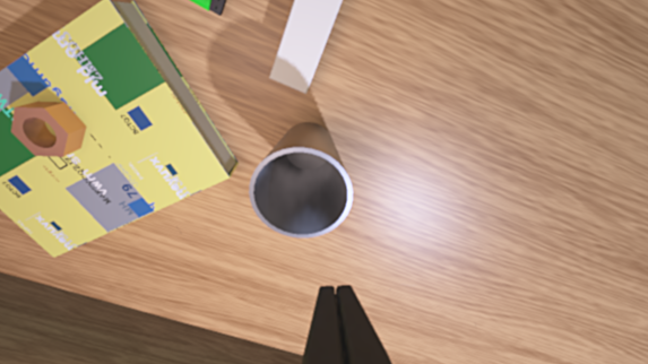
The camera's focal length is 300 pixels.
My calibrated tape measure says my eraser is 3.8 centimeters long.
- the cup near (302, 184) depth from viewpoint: 26.9 centimeters
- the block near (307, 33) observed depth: 21.5 centimeters
